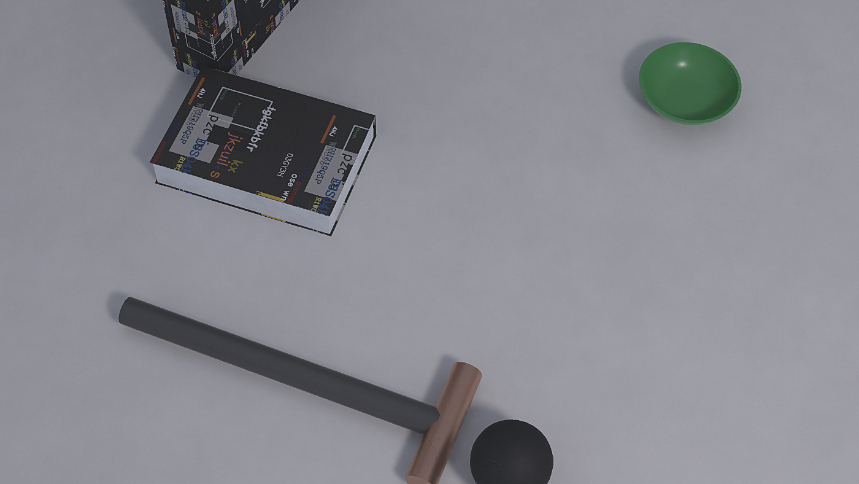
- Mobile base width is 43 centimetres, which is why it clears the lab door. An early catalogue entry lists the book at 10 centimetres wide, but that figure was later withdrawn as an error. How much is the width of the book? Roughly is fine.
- 12 centimetres
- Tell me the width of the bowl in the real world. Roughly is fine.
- 10 centimetres
